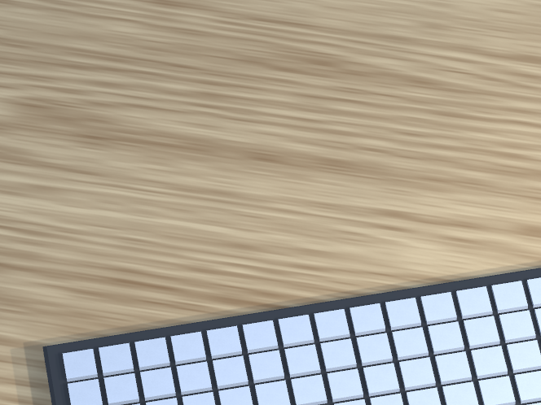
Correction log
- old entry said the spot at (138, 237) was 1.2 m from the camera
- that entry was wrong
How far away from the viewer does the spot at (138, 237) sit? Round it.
1.9 m, roughly.

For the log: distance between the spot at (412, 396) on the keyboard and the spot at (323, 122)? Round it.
Looks like 0.2 m.

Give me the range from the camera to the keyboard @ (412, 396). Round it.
Close to 1.8 m.

